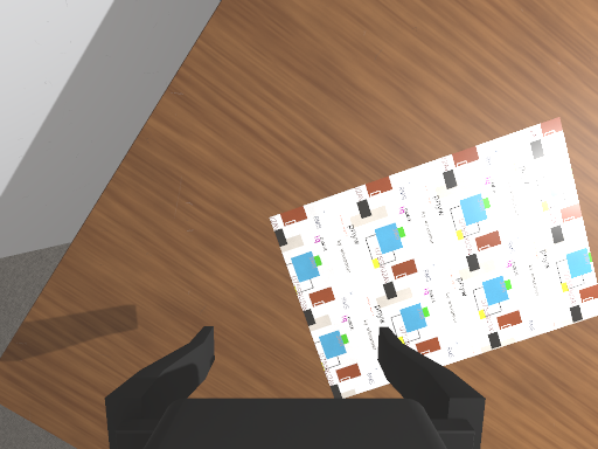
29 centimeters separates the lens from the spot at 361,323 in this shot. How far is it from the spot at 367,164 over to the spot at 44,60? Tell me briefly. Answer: It comes to 41 centimeters.
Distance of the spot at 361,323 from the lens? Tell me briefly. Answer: Using the given value, 29 centimeters.
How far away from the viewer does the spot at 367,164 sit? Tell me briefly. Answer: Depth: 27.2 centimeters.
